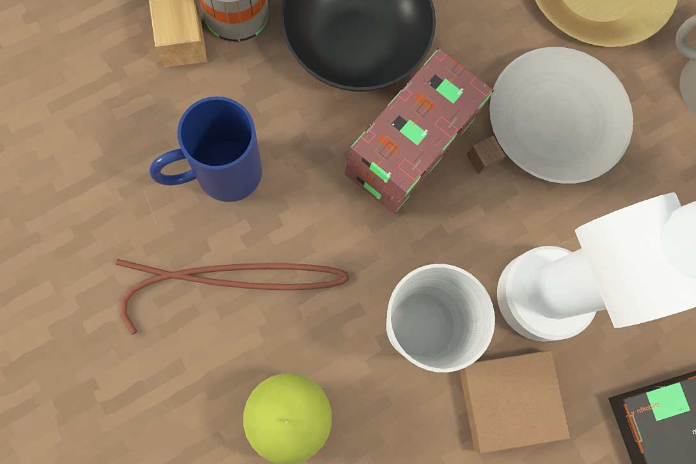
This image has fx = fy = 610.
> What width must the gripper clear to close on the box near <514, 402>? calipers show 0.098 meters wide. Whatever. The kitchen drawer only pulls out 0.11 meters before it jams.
0.098 meters.
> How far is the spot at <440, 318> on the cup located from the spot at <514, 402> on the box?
0.112 meters.
